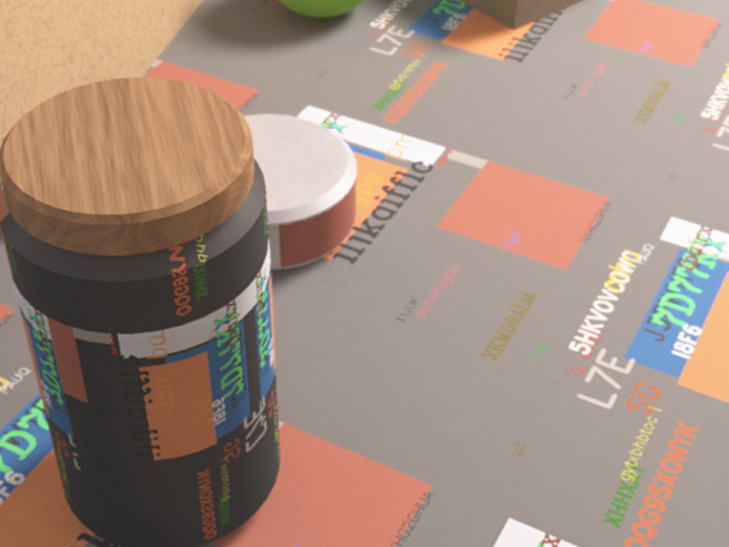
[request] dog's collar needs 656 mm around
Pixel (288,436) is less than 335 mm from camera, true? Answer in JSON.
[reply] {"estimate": false}
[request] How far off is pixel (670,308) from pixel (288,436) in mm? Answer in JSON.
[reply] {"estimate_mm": 183}
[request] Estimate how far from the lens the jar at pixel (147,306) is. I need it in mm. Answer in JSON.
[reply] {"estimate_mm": 345}
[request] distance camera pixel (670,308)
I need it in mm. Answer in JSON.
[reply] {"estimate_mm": 528}
